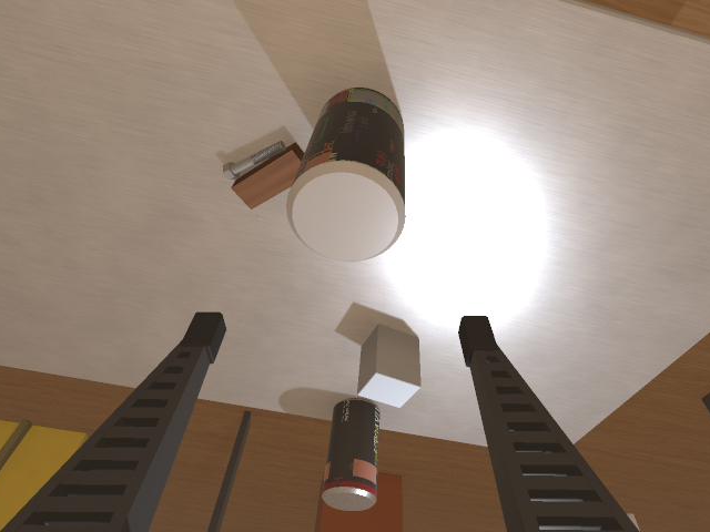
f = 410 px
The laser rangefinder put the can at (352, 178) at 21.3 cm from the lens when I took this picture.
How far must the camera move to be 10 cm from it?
It works out to 11.3 cm.
